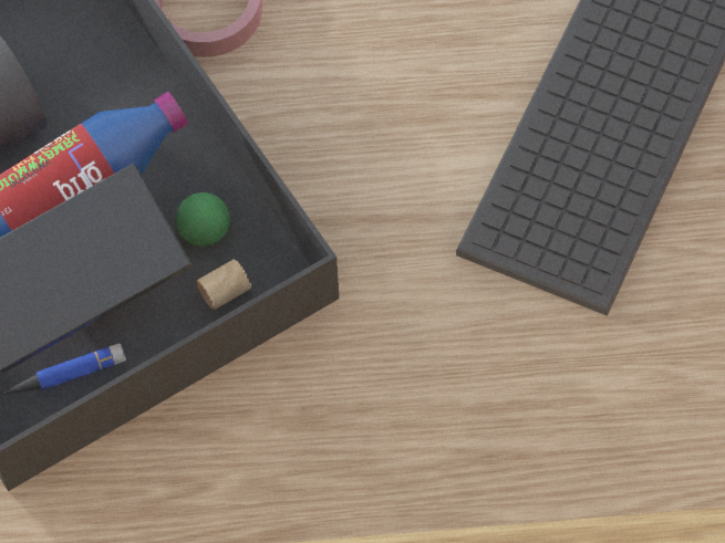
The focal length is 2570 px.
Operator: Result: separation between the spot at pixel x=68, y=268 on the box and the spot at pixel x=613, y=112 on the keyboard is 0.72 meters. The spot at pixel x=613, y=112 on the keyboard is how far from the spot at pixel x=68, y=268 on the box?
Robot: 0.72 meters
